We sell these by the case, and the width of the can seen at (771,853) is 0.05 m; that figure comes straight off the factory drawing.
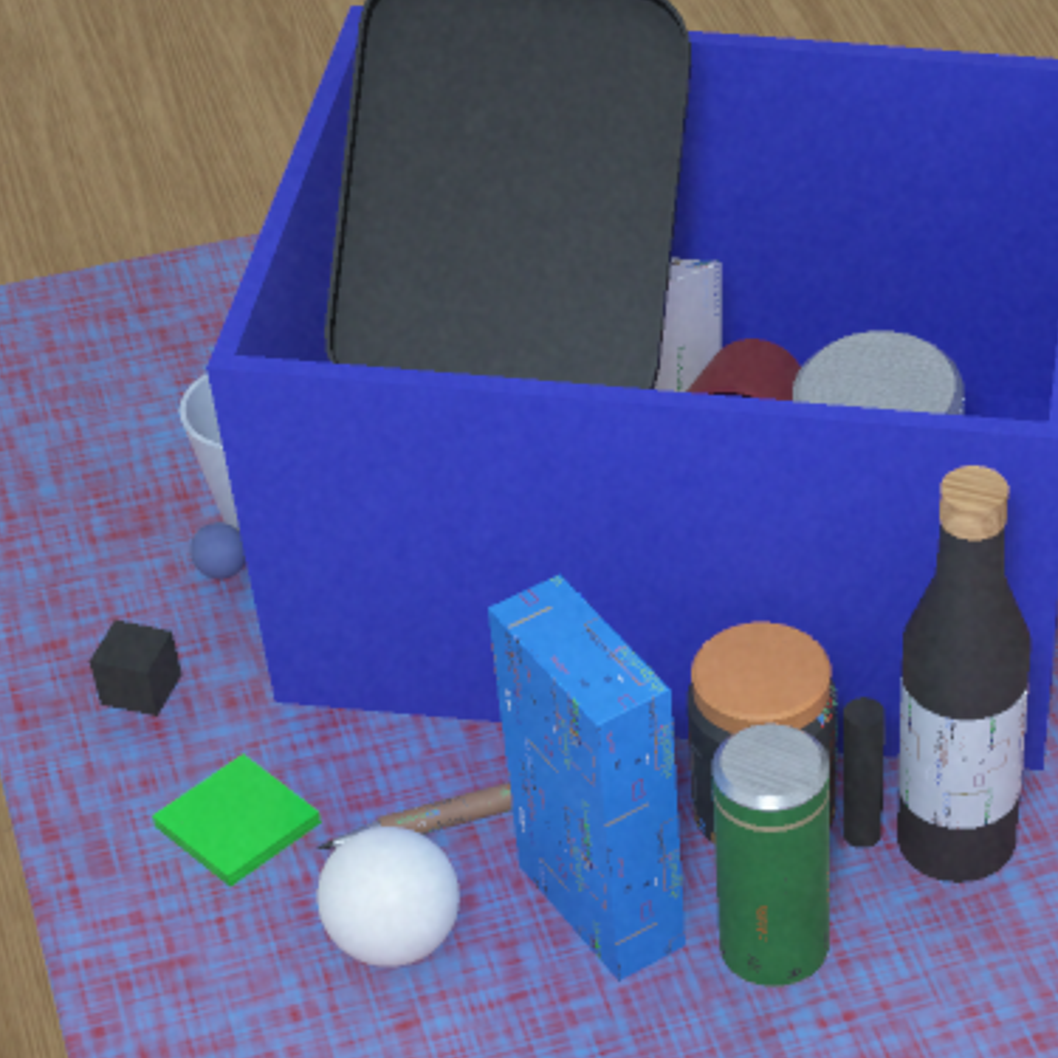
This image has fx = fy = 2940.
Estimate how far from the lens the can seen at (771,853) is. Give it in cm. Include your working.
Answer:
Physical size ≈ 5.0 cm (given)
Edge pixels: (718, 856), (828, 856)
Size in pixels = 828 - 718 = 110 px
Depth = focal length · physical size / size in pixels = 2940 · 5.0 / 110 = 133.6 cm
